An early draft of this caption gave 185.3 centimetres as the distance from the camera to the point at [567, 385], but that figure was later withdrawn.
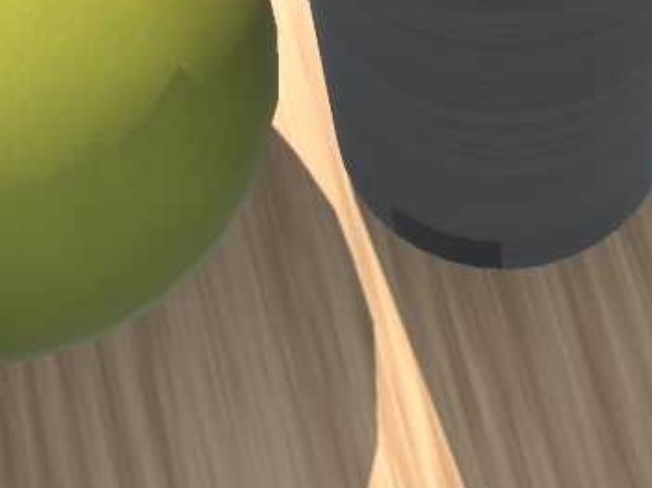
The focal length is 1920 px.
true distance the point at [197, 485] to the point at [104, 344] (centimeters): 2.7
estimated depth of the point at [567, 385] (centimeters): 28.9
